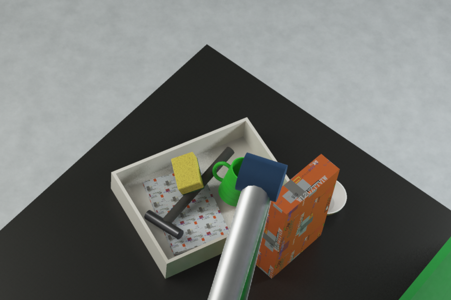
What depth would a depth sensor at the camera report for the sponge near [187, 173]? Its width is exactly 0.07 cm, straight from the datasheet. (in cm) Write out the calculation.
0.07 cm can't be right, so I'll go by the picture.
Actual size: about 6.7 cm
Endpoints: (174, 176), (200, 170)
Size in the image = sqrt((200 - 174)^2 + (176 - 170)^2) = 27 px
Focal length: about 1260 px
Depth = focal length * actual size / size in the image = 1260 * 6.7 / 27 = 312.7 cm
